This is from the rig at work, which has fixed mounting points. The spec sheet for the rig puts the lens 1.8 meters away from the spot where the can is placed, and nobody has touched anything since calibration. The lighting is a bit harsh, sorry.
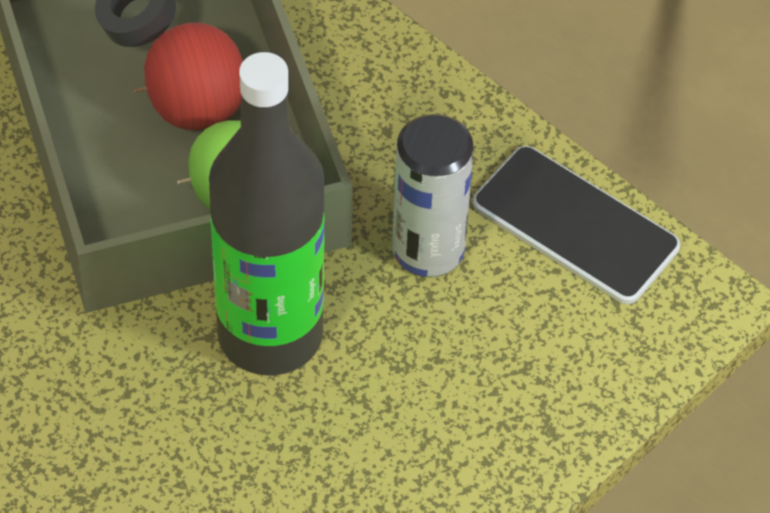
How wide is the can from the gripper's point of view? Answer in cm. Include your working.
Depth = 180.0 cm (your figure)
Endpoints: (395, 193), (468, 196)
Size in the image = sqrt((468 - 395)^2 + (196 - 193)^2) = 73 px
Focal length ≈ 2640 px
Real size = depth * size in the image / focal length = 180.0 * 73 / 2640 = 5.0 cm
